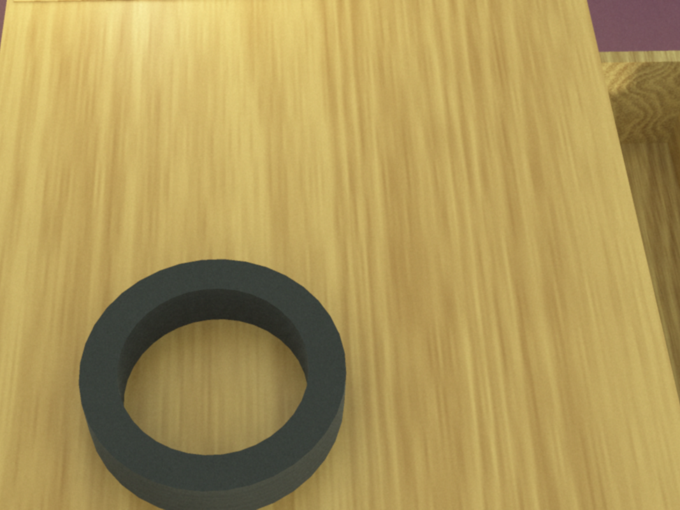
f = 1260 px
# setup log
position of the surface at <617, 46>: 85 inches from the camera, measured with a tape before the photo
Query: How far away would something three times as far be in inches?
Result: 255 inches
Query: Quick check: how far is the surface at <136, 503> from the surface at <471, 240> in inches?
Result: 8 inches
